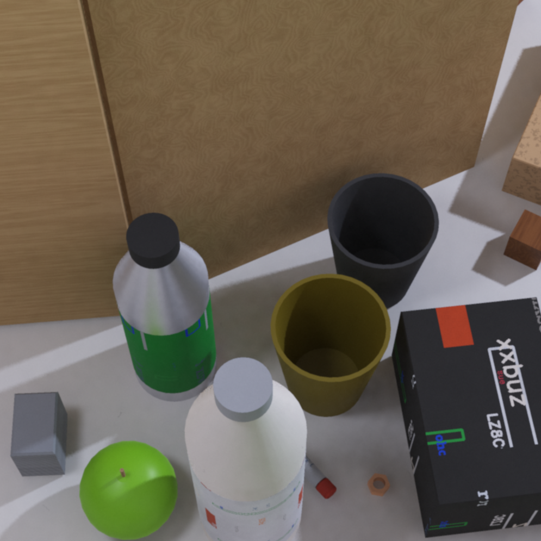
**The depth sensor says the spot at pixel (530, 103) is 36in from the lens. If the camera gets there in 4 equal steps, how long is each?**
9in

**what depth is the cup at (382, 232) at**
About 32.8in

